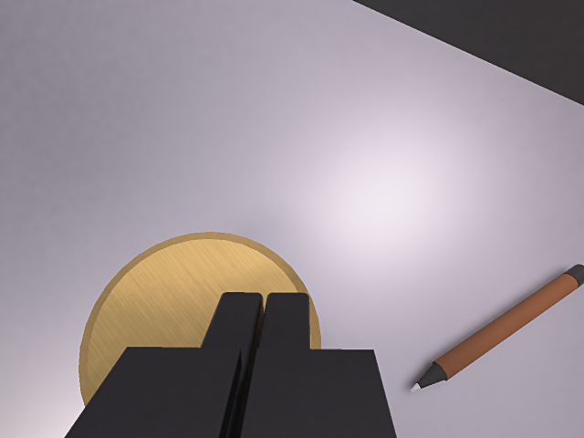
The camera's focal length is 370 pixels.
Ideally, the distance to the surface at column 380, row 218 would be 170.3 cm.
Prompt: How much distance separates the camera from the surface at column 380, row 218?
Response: 25.7 cm

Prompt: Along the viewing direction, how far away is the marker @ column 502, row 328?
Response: 22.5 cm

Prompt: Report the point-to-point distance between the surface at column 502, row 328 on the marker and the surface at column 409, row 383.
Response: 6.6 cm

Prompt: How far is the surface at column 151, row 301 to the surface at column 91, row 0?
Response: 30.3 cm

